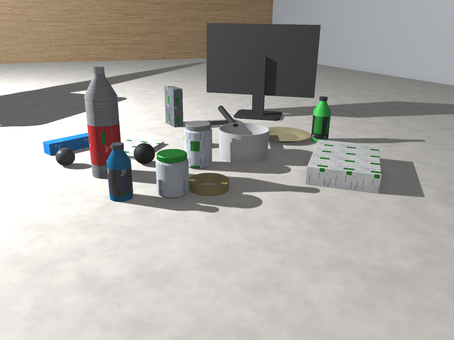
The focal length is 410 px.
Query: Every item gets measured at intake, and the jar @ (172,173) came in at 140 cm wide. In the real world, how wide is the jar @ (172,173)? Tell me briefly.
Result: About 8.2 cm, going by the photo. Is 140 cm a typo?
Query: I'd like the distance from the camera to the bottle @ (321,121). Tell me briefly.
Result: I'd estimate 153 cm.
